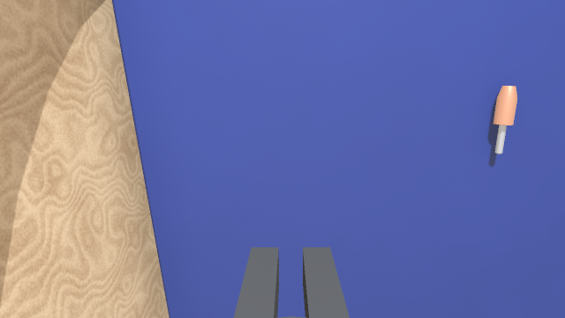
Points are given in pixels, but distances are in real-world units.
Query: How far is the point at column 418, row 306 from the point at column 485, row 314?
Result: Around 4.7 centimetres.
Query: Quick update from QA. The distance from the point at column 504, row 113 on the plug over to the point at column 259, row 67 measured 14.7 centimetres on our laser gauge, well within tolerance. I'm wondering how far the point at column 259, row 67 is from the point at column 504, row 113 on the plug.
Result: It comes to 14.7 centimetres.
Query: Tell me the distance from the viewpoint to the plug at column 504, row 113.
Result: 20.2 centimetres from the camera.
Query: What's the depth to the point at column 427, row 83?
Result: It's 20.8 centimetres away.
